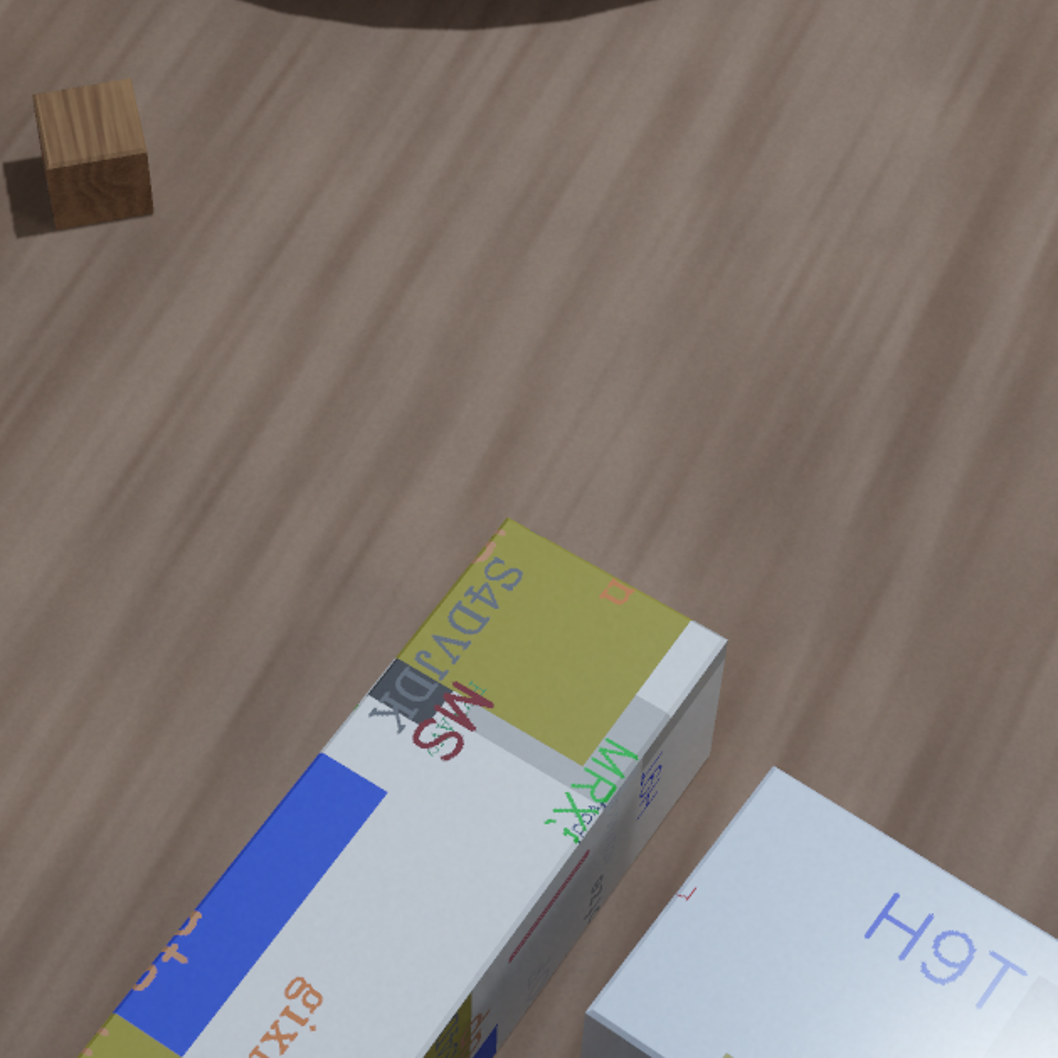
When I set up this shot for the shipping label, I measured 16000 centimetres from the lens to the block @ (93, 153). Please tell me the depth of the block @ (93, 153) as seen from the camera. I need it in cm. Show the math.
16000 centimetres can't be right, so I'll go by the picture.
True span ~ 2.0 cm
Endpoints: (44, 162), (145, 144)
Span in pixels = sqrt((145 - 44)**2 + (162 - 144)**2) = 103 px
Focal length ~ 3000 px
Distance = focal length * true span / span in pixels = 3000 * 2.0 / 103 = 58.3 cm
